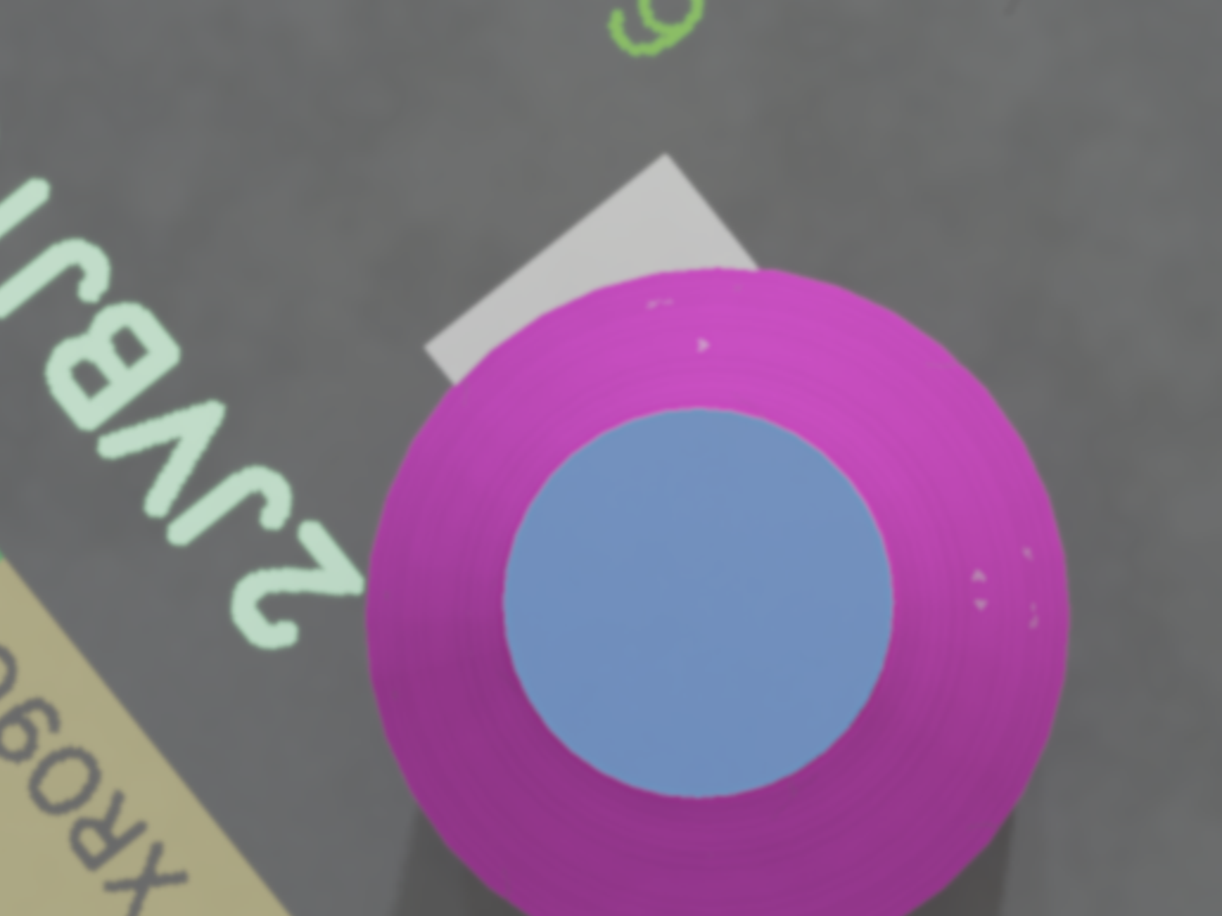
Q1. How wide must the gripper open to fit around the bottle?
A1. about 60 millimetres

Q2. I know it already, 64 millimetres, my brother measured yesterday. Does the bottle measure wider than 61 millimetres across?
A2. yes

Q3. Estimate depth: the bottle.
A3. about 461 millimetres

